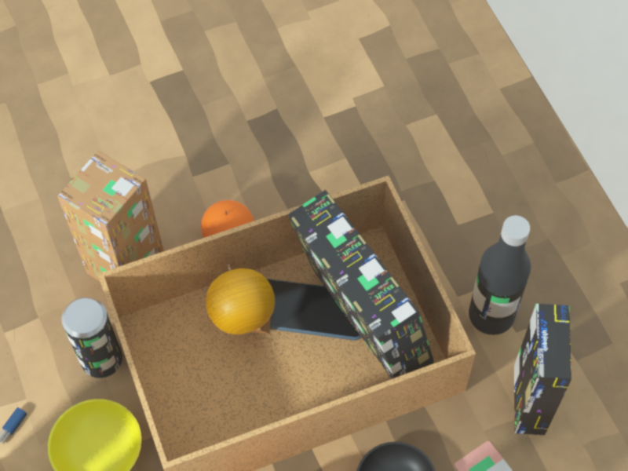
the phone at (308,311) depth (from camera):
156 centimeters.
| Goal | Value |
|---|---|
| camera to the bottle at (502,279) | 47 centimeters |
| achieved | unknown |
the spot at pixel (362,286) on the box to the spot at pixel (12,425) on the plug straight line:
47 centimeters.
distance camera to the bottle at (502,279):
143 centimeters.
